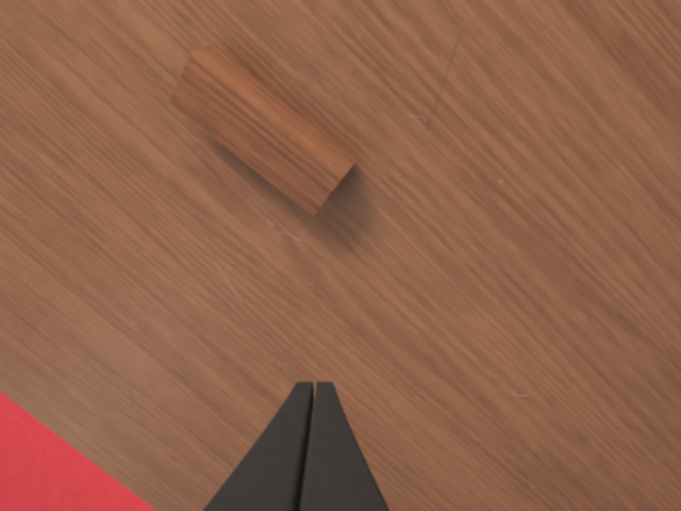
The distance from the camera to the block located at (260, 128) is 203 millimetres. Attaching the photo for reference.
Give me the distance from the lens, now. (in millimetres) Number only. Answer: 203
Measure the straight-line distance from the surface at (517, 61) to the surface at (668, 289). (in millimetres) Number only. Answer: 109
